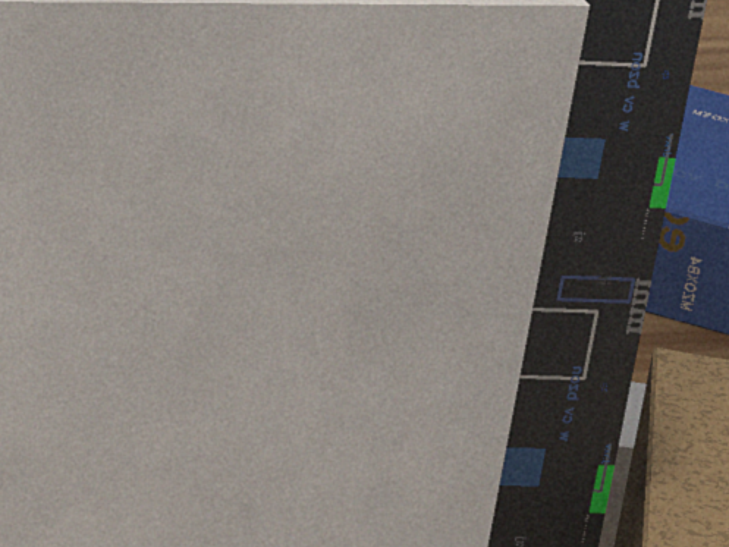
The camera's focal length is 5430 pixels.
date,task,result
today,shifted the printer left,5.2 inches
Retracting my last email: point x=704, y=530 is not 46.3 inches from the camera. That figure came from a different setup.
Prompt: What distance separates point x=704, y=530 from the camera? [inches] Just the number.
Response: 39.4

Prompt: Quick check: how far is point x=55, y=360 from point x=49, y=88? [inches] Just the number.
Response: 1.8

